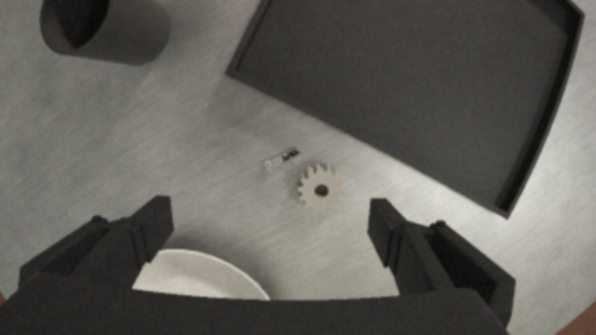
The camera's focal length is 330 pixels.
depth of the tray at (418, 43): 26.4 centimetres.
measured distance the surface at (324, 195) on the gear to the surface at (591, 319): 247.6 centimetres.
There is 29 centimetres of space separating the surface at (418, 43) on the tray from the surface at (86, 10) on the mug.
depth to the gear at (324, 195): 28.2 centimetres.
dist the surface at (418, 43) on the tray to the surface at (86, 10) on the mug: 29 centimetres.
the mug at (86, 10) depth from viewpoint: 20.9 centimetres.
